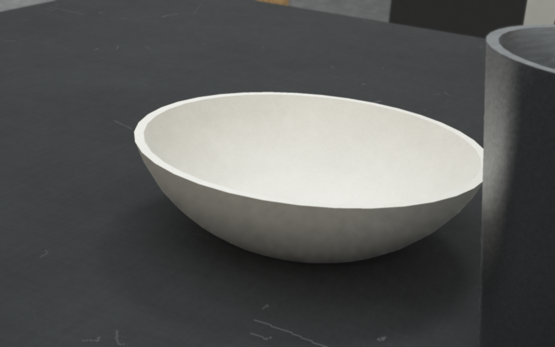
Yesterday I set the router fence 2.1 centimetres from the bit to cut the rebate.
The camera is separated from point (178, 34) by 60.3 centimetres.
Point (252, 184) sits 35.7 centimetres from the camera.
